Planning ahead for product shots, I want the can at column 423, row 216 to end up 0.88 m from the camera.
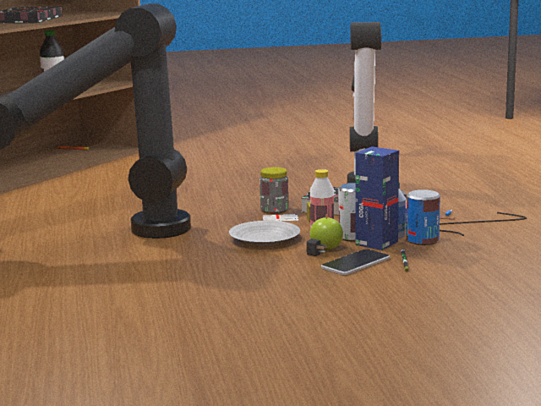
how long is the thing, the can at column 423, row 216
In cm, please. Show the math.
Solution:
Distance ≈ 221.3 cm
Endpoints: (423, 189), (423, 244)
Size in pixels = 244 - 189 = 55 px
Focal length ≈ 990 px
True size = distance × size in pixels / focal length = 221.3 × 55 / 990 = 12.3 cm
